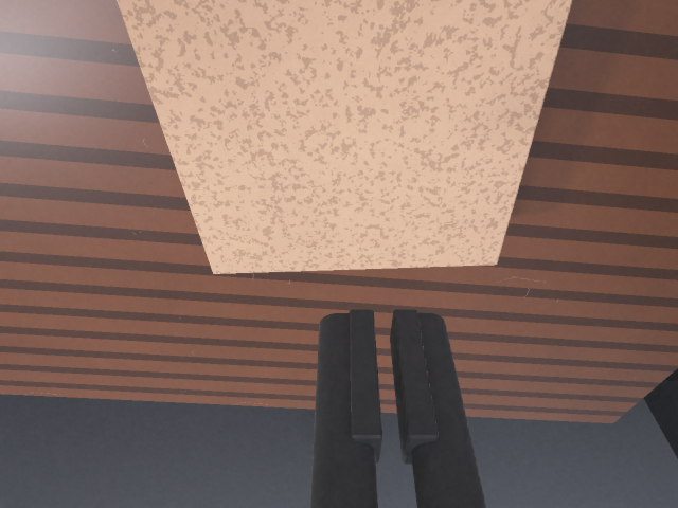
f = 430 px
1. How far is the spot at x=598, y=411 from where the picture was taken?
0.426 m.
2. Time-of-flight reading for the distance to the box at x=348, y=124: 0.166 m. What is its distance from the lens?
0.166 m.
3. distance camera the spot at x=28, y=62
0.186 m.
